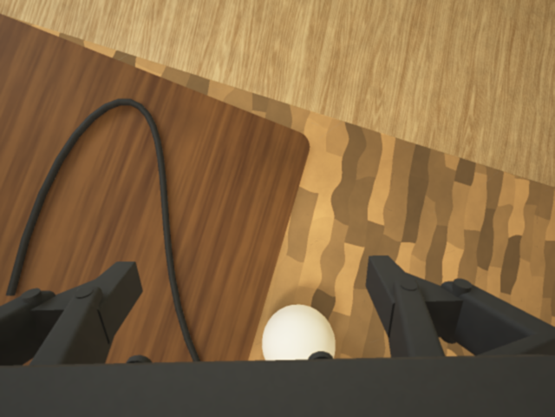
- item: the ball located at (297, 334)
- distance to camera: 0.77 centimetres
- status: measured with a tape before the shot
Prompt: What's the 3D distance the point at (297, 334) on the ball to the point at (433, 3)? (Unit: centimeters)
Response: 167.6 centimetres

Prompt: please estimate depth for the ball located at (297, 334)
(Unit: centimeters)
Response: 0.77 centimetres can't be right. It looks like about 25.1 centimetres.

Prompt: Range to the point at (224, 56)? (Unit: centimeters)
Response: 112.9 centimetres

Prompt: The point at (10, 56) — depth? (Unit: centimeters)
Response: 26 centimetres

